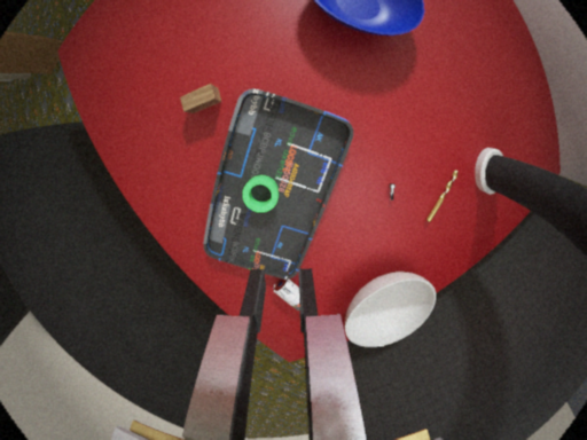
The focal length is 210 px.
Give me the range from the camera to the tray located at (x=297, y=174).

~29.7 centimeters

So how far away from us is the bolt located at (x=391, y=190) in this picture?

~30.3 centimeters

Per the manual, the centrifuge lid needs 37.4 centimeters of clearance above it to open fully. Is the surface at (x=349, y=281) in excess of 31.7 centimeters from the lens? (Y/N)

Y

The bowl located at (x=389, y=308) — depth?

~40.4 centimeters

